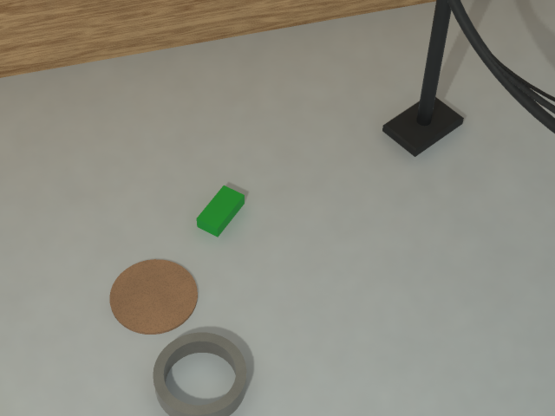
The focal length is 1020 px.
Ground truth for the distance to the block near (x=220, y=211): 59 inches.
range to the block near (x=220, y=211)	59 inches
